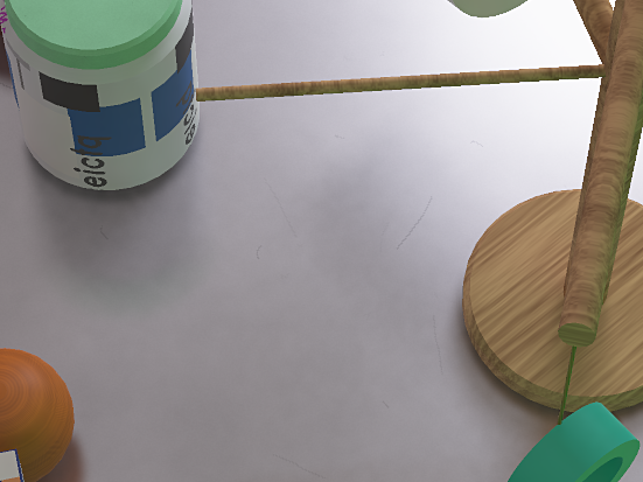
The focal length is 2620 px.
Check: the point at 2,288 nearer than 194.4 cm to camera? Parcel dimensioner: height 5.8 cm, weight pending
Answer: Yep.
